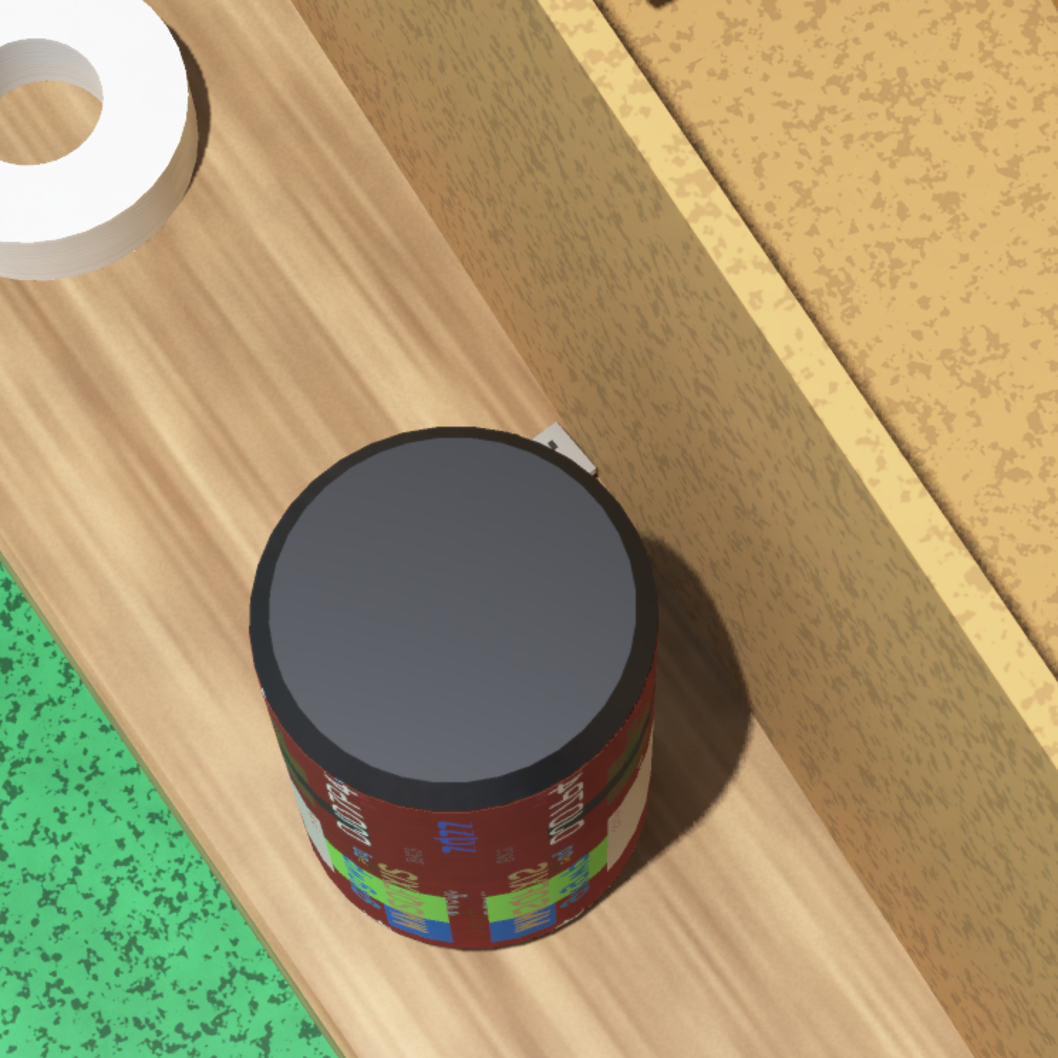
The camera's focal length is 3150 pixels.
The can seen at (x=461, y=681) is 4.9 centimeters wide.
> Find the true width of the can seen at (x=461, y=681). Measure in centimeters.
4.9 centimeters
